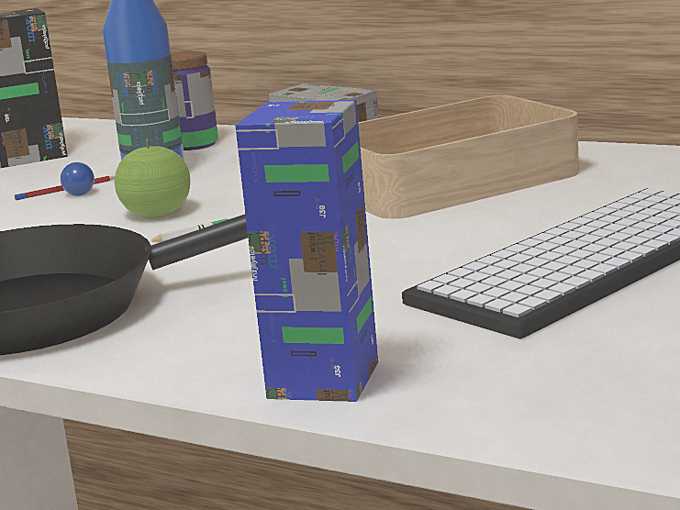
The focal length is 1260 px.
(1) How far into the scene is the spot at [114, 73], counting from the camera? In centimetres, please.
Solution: Approx. 148.4 centimeters
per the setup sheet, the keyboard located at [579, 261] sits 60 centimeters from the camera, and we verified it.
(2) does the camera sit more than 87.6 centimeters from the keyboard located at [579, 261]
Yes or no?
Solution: No
